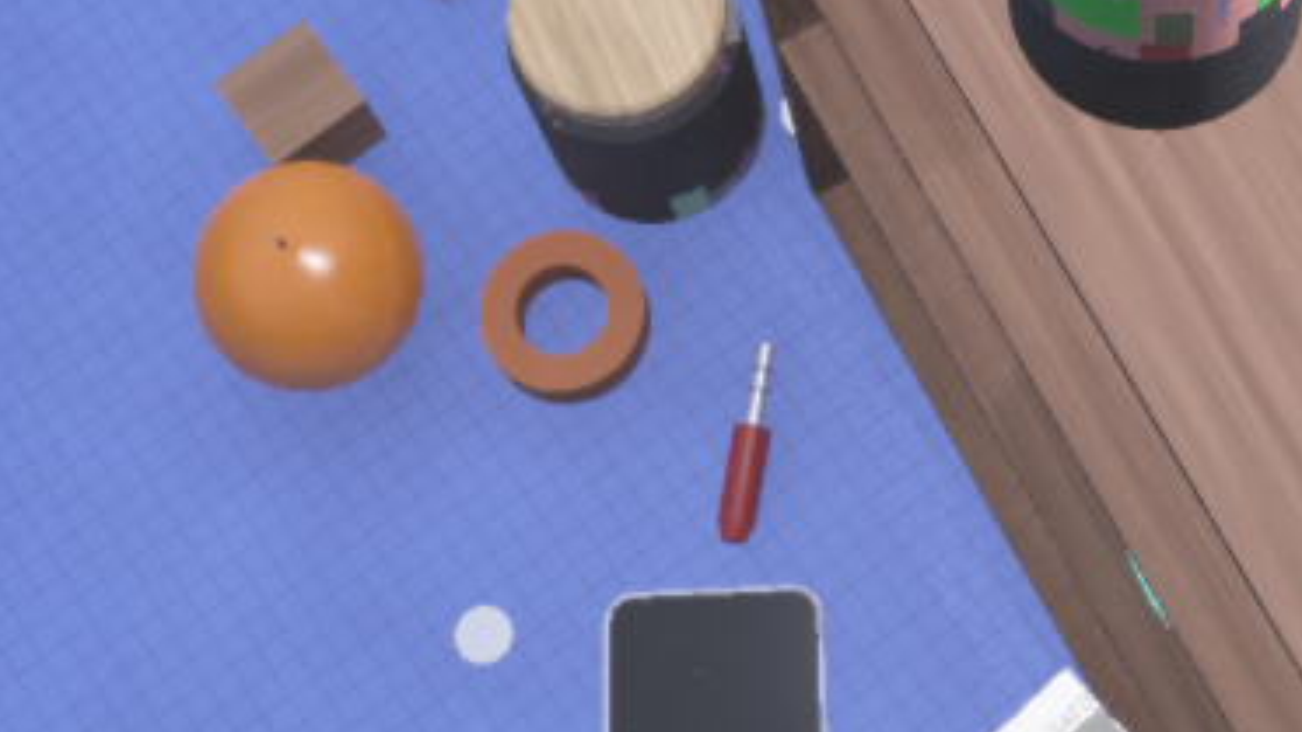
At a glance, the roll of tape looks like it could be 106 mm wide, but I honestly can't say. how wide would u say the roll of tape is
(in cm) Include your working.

Distance from the camera: about 108.7 cm
Opposite edges: (491, 354), (638, 280)
Size in the image = sqrt((638 - 491)^2 + (354 - 280)^2) = 165 px
Focal length: about 3180 px
Physical size = distance from the camera * size in the image / focal length = 108.7 * 165 / 3180 = 5.6 cm
